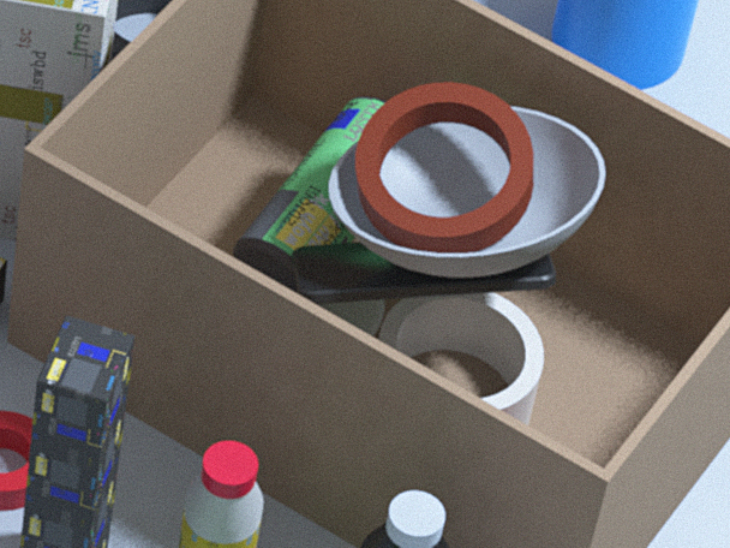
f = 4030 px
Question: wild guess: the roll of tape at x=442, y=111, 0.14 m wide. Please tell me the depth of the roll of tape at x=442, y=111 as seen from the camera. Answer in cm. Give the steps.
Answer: Real size ≈ 10.1 cm
Edges: (355, 168), (533, 168)
Size in the image = 533 - 355 = 178 px
Distance from the camera = focal length · real size / size in the image = 4030 · 10.1 / 178 = 228.7 cm
